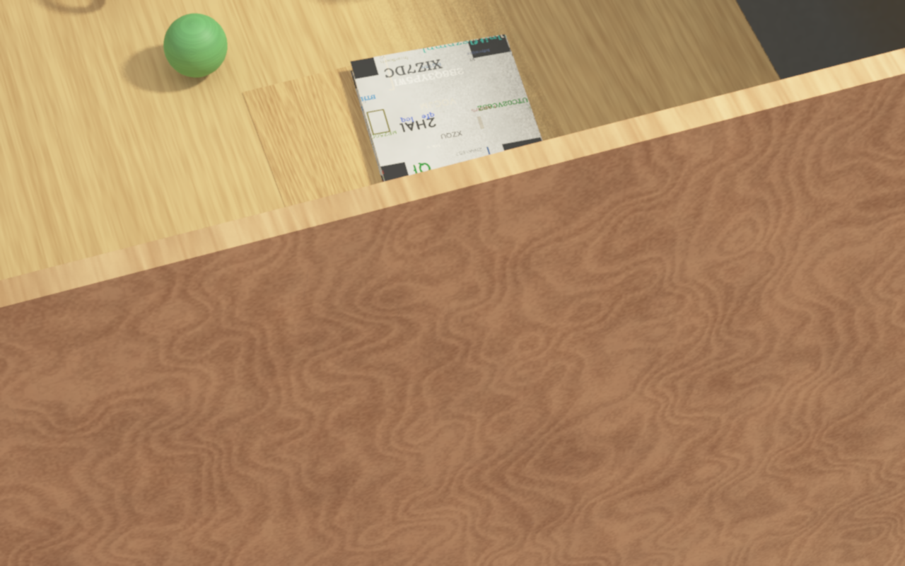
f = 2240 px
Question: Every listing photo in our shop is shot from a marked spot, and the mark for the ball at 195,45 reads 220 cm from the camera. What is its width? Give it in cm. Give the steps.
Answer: Depth = 220.0 cm (as stated)
Opposite edges: (167, 59), (224, 31)
Apparent size = √((224 − 167)² + (59 − 31)²) = 64 px
Real size = depth × apparent size / focal length = 220.0 × 64 / 2240 = 6.3 cm
